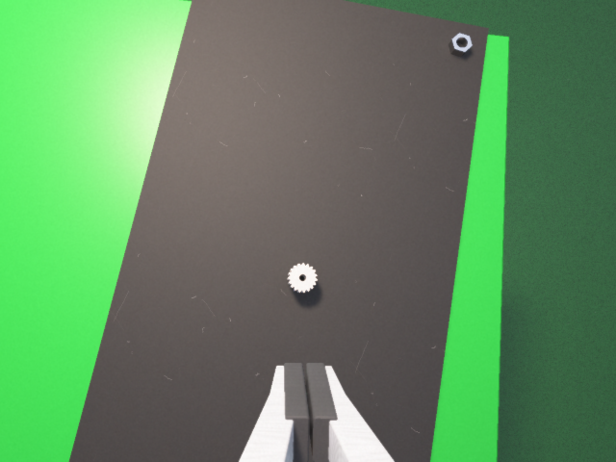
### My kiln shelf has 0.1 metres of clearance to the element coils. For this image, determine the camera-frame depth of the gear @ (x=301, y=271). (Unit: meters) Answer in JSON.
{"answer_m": 0.391}

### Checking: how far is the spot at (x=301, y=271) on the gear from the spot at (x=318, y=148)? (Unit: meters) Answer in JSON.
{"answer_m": 0.132}

